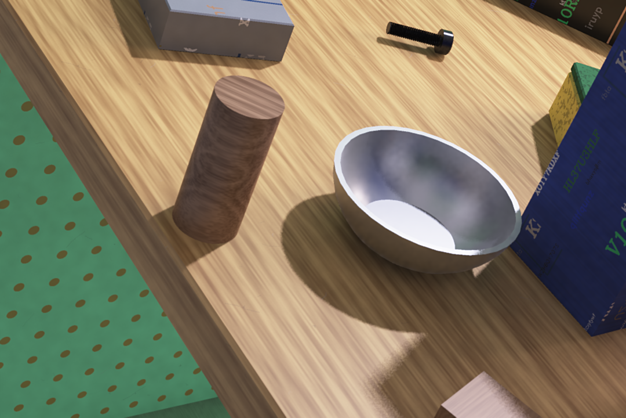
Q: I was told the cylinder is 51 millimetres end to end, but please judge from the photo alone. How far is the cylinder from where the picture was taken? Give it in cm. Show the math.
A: True span ~ 7.6 cm
Opposite edges: (200, 241), (255, 79)
Span in pixels = sqrt((255 - 200)**2 + (241 - 79)**2) = 171 px
Focal length ~ 1290 px
Depth = focal length * true span / span in pixels = 1290 * 7.6 / 171 = 57.3 cm
